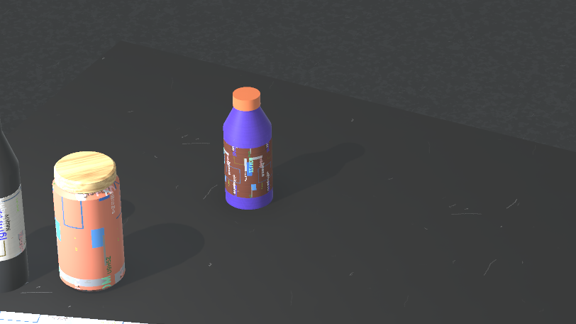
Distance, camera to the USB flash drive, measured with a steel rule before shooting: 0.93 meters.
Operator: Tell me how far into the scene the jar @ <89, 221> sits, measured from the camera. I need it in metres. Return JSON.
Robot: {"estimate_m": 2.48}
